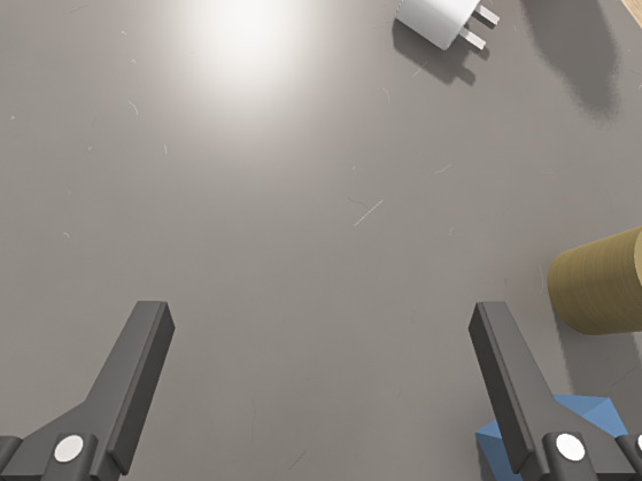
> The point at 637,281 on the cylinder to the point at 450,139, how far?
approx. 10.6cm
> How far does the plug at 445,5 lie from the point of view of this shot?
approx. 22.1cm
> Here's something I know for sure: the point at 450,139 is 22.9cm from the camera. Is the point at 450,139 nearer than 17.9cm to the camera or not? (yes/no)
no
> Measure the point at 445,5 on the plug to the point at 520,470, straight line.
approx. 21.4cm
